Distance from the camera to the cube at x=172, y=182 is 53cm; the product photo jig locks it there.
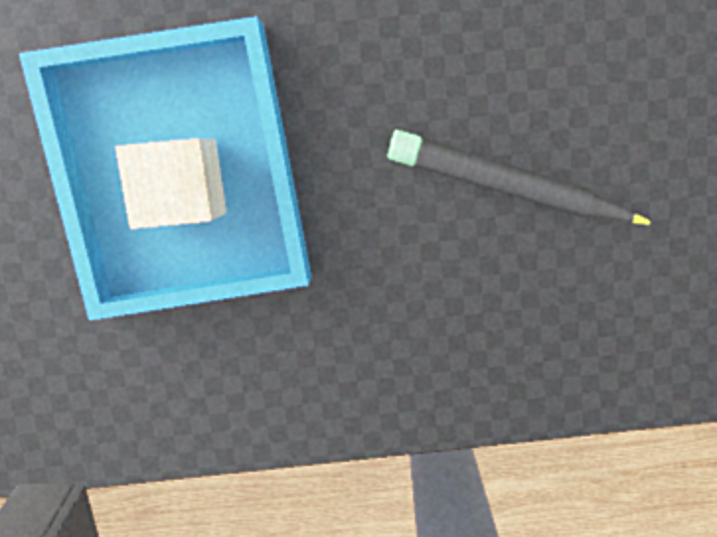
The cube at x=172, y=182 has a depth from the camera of 53cm.
